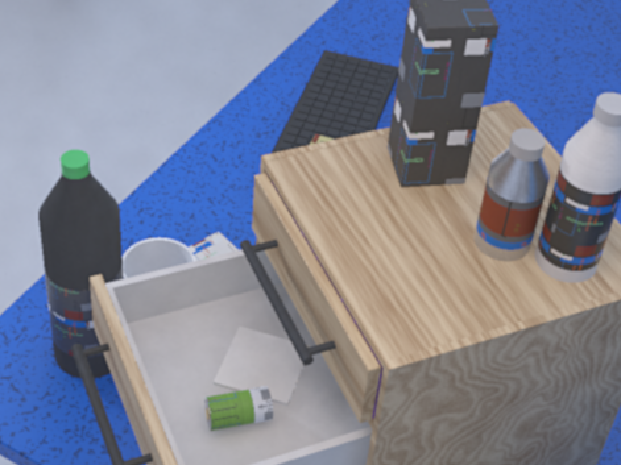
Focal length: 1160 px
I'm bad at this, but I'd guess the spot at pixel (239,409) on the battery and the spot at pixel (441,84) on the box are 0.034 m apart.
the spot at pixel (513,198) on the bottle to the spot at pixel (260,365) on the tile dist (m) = 0.326
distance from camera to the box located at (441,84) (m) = 1.059
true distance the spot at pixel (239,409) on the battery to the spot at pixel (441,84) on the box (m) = 0.362
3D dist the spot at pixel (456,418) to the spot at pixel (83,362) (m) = 0.36
